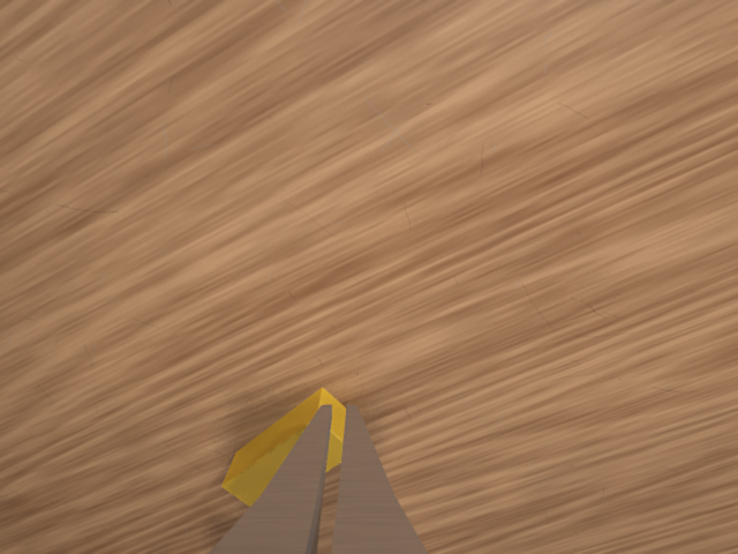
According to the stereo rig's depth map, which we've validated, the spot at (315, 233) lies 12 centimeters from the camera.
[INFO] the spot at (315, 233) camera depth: 12 centimeters.
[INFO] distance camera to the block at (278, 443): 13 centimeters.
